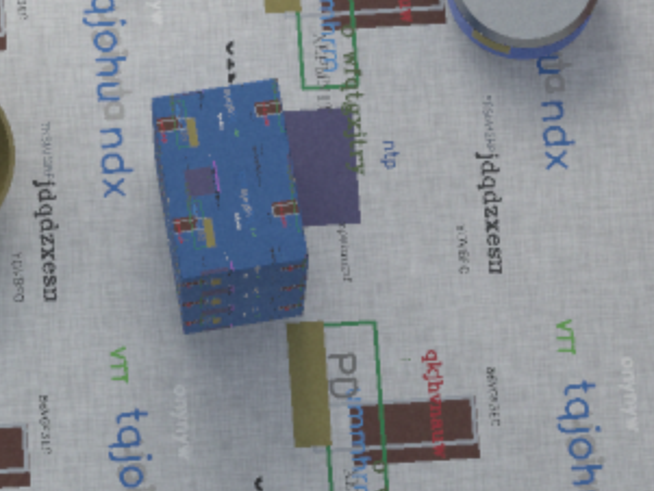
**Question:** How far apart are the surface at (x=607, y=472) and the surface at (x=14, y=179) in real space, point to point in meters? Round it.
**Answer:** 0.4 m.

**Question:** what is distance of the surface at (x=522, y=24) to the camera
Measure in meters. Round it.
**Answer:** 2.3 m.

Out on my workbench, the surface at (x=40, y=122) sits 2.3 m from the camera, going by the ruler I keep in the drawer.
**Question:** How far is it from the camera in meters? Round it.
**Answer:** 2.3 m.

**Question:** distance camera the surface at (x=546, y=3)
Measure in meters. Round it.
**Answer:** 2.3 m.

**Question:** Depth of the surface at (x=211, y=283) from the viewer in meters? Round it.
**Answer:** 2.1 m.

